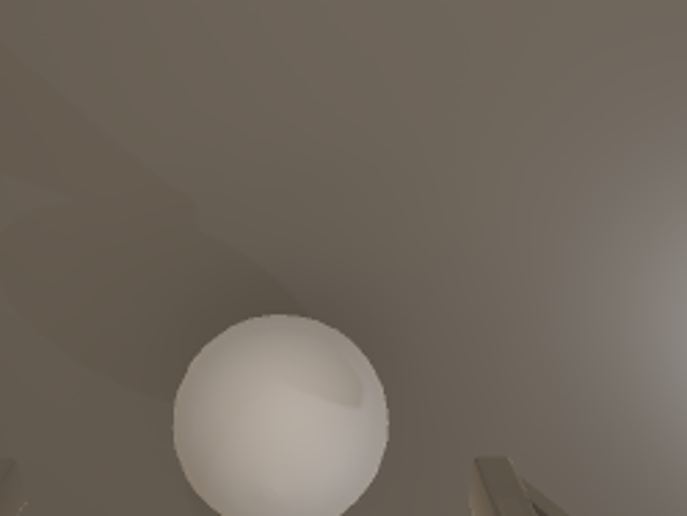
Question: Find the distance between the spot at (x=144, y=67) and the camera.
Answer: 120 millimetres.

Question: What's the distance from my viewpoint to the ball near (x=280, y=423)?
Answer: 101 millimetres.

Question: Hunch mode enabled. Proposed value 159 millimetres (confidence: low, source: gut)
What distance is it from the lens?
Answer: 101 millimetres.

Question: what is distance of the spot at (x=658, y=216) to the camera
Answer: 131 millimetres.

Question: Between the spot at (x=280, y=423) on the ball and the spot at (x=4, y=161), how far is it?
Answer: 80 millimetres.

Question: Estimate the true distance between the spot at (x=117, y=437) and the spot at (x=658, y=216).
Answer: 132 millimetres.

